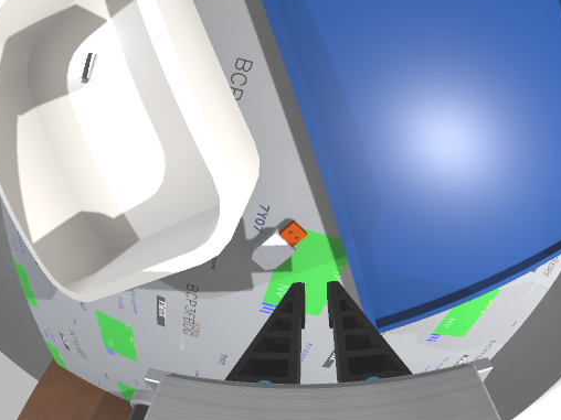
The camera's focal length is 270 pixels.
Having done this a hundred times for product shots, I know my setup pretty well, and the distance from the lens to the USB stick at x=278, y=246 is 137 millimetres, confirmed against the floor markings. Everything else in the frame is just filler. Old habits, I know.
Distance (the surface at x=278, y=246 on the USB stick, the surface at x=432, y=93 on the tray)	106 millimetres
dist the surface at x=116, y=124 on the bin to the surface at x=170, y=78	74 millimetres
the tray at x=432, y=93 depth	105 millimetres
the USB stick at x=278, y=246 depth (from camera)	137 millimetres
